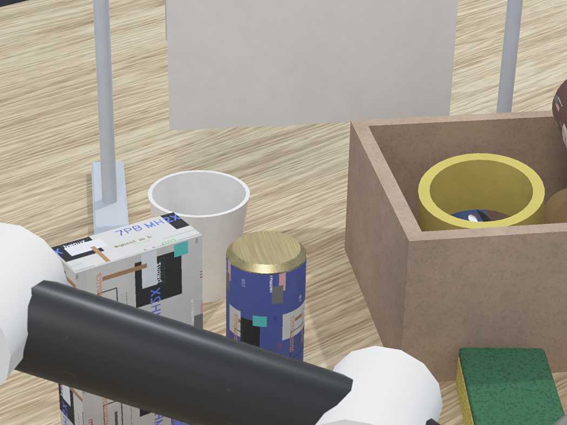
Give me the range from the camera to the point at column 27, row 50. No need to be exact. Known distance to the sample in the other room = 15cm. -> 158cm
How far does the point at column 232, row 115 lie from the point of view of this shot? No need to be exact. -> 120cm
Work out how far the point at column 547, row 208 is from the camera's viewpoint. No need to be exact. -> 116cm
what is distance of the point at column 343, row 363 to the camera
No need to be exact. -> 72cm
